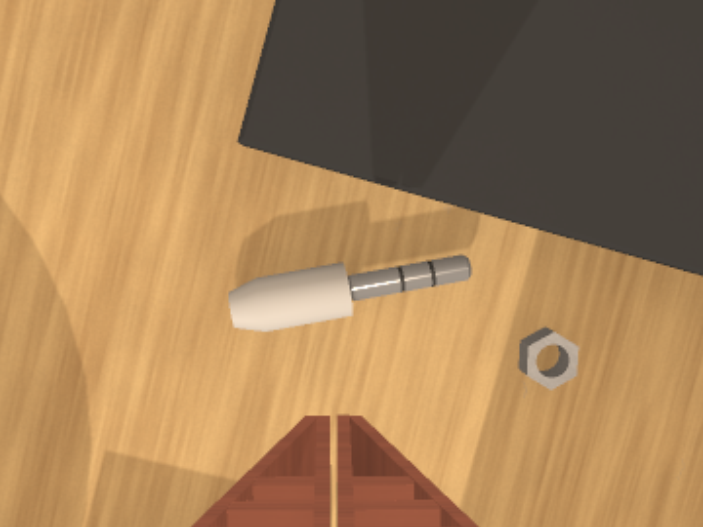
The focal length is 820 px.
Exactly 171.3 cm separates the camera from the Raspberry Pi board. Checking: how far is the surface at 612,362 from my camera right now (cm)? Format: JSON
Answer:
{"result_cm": 21.5}
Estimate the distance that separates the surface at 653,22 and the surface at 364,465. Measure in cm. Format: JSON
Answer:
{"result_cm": 8.5}
